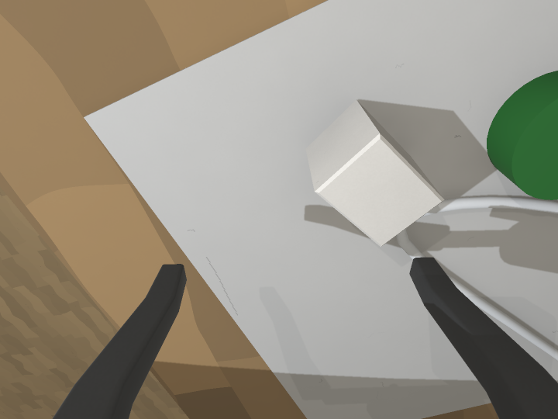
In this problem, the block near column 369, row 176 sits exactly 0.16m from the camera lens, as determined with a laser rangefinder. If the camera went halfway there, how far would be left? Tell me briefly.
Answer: Going by the figure you gave, it's 0.08m.
